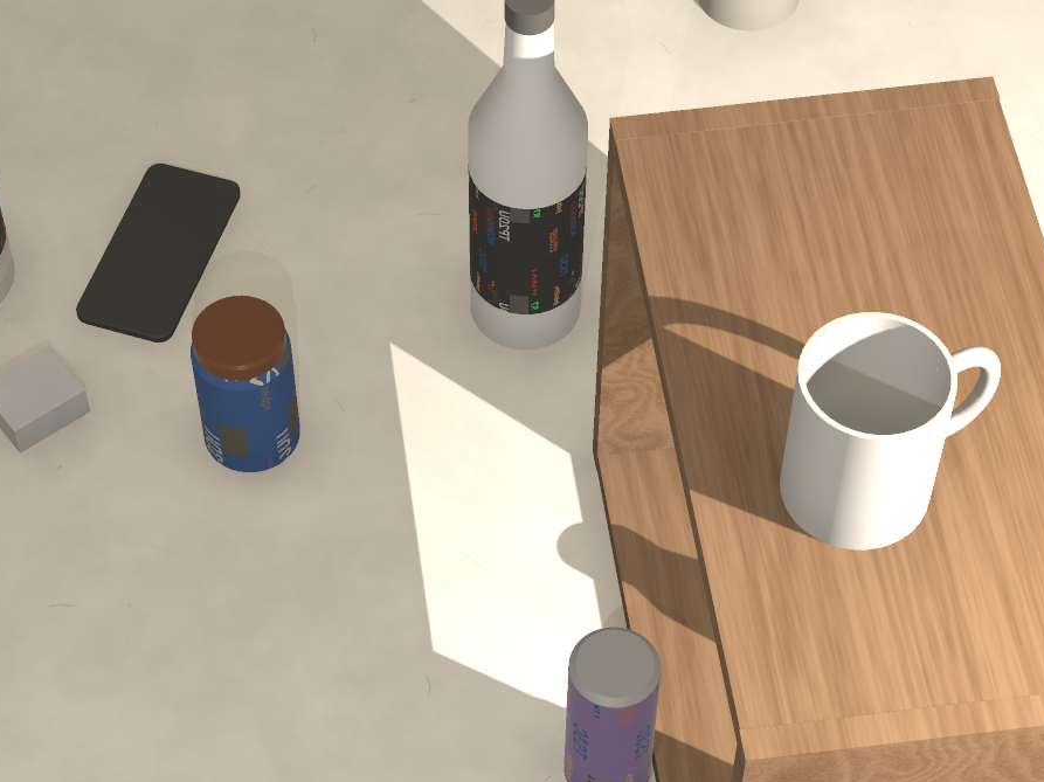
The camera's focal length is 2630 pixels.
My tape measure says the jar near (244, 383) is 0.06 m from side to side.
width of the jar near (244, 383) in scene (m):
0.06
